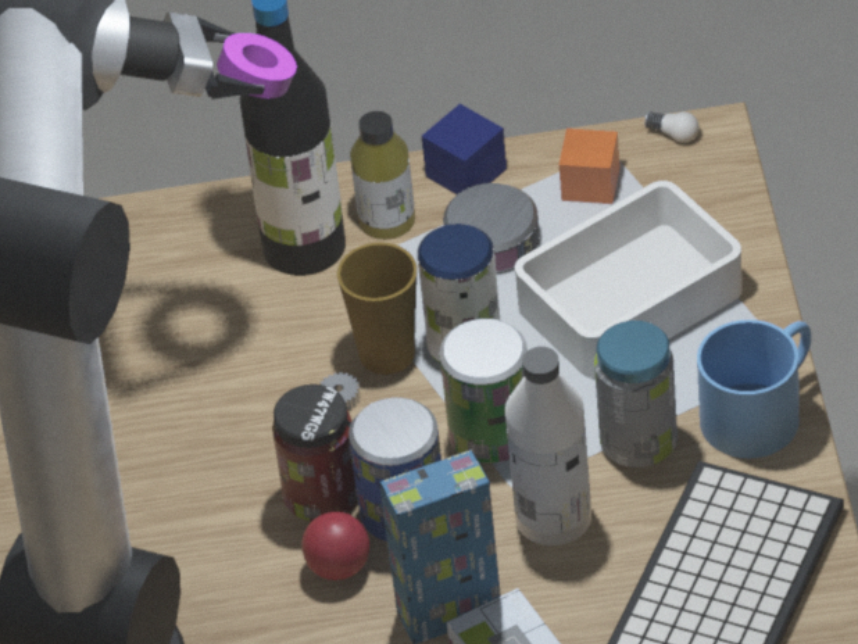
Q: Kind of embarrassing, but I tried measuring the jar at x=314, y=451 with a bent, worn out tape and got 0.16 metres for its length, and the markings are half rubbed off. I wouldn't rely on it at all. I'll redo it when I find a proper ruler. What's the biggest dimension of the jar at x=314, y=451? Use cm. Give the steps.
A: Distance from the camera ~ 351.1 cm
Opposite edges: (308, 384), (319, 516)
Size in pixels = sqrt((319 - 308)**2 + (516 - 384)**2) = 132 px
Focal length ~ 4180 px
Physical size = distance from the camera * size in pixels / focal length = 351.1 * 132 / 4180 = 11.1 cm
